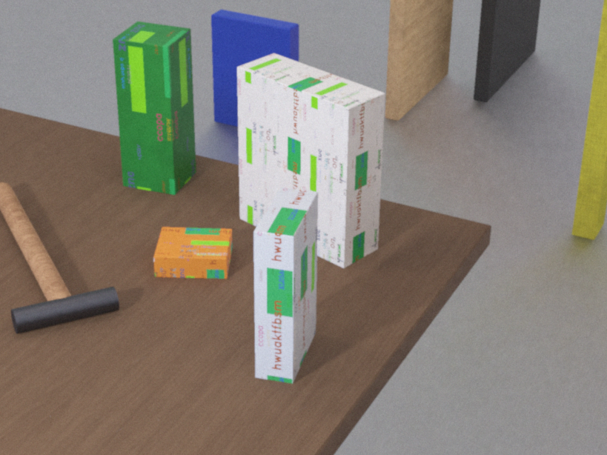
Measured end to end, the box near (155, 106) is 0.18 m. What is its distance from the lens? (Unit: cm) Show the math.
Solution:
Real size ≈ 18.0 cm (given)
Edge pixels: (151, 23), (157, 191)
Size in pixels = √((157 - 151)² + (191 - 23)²) = 168 px
Focal length ≈ 1210 px
Distance = focal length · real size / size in pixels = 1210 · 18.0 / 168 = 129.6 cm
